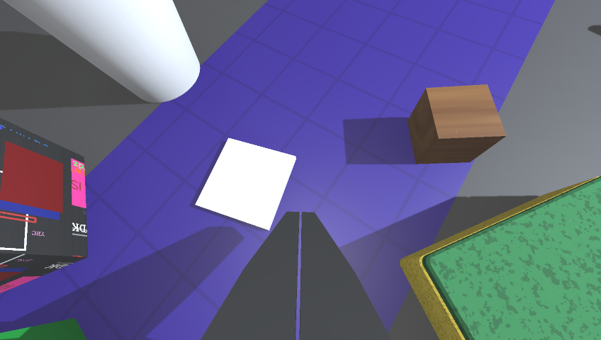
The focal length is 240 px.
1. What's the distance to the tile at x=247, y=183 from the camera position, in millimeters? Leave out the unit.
145
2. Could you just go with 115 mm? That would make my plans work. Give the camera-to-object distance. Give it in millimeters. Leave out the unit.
145
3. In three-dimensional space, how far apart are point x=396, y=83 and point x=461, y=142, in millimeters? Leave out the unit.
68
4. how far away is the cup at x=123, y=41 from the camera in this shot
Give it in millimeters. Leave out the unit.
129
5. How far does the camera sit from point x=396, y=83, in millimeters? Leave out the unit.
168
